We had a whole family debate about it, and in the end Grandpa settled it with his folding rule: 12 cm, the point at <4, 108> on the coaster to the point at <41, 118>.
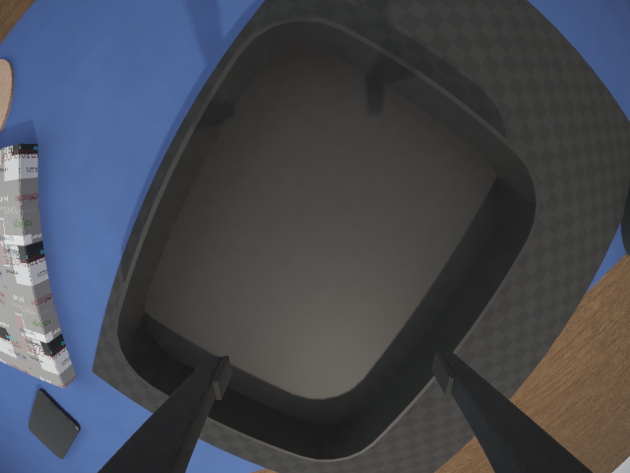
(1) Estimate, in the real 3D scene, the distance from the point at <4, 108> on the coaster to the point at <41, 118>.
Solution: 12 cm
